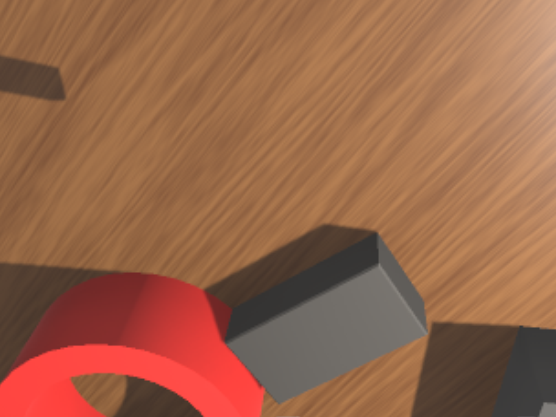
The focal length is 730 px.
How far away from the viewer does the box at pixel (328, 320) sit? Around 27.5 cm.
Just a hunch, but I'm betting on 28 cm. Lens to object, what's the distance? Around 27.5 cm.
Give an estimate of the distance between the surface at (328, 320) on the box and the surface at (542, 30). Around 12.7 cm.
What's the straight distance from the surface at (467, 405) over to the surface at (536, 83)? Around 14.8 cm.
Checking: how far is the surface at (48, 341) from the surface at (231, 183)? Around 8.8 cm.
